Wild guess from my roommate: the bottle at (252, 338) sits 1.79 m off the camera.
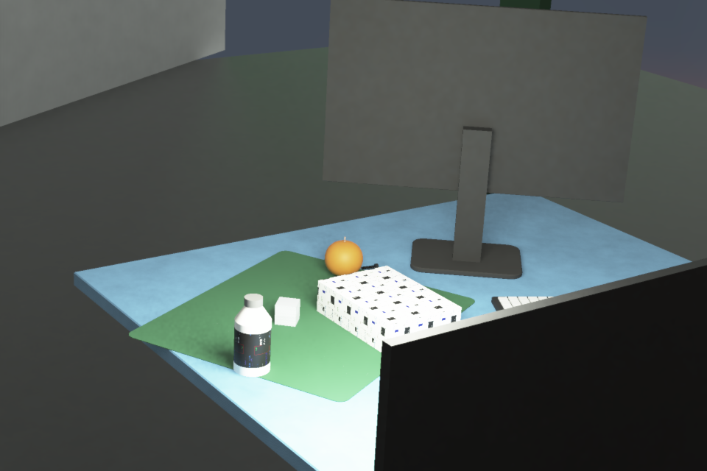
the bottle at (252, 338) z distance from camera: 2.1 m.
